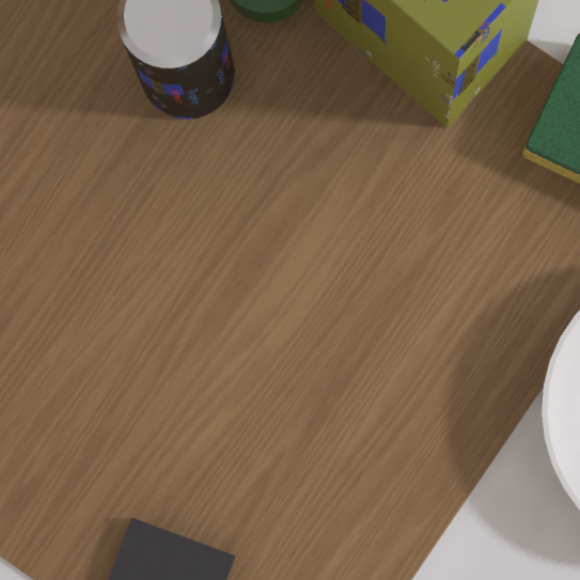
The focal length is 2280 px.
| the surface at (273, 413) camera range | 1.27 m. |
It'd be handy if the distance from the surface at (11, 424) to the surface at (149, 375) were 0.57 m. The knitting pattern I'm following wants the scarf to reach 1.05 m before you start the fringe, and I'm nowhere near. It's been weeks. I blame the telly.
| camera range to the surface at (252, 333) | 1.27 m. |
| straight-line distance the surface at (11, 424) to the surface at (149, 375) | 0.08 m. |
